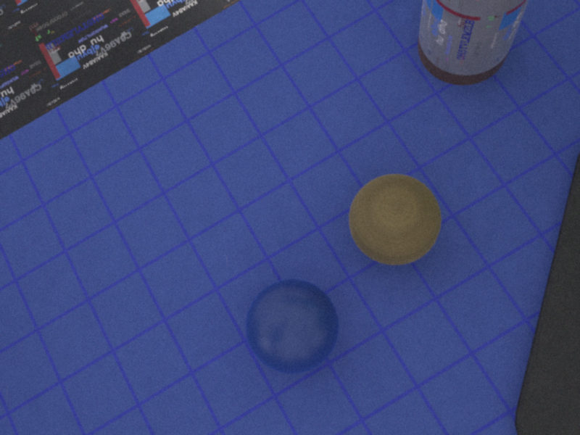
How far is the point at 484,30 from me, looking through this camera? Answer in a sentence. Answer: The point at 484,30 sits about 38.5 centimeters away.
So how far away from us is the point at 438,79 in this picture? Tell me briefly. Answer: Approximately 45.7 centimeters.
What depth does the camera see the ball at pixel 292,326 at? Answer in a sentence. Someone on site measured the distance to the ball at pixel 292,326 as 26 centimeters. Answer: The depth is 26 centimeters.
